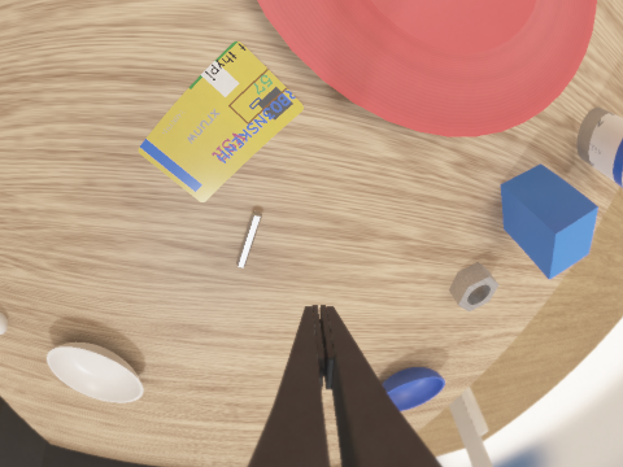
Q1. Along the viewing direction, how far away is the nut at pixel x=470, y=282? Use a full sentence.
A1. The distance between the lens and the nut at pixel x=470, y=282 is 252 mm.

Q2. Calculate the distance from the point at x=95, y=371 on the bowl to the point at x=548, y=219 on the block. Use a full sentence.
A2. The distance from the point at x=95, y=371 on the bowl to the point at x=548, y=219 on the block is 444 mm.

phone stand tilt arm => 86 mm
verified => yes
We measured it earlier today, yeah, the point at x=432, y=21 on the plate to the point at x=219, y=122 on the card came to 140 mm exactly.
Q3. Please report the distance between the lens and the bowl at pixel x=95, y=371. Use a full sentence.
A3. The camera depth at the bowl at pixel x=95, y=371 is 292 mm.

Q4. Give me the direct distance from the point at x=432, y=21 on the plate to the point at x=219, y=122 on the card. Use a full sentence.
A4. In the real scene, the point at x=432, y=21 on the plate and the point at x=219, y=122 on the card are separated by 140 mm, point to point.

